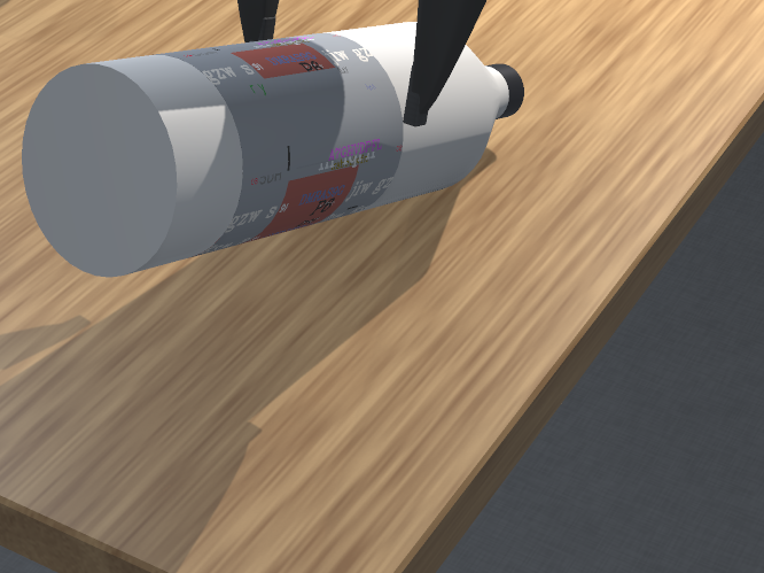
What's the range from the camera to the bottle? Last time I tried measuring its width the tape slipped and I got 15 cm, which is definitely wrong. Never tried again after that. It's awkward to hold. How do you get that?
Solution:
True span ≈ 8.5 cm
Edges: (250, 43), (297, 228)
Apparent span = √((297 − 250)² + (228 − 43)²) = 191 px
Focal length ≈ 1780 px
Distance from the camera = focal length × true span ÷ apparent span = 1780 × 8.5 ÷ 191 = 79.2 cm
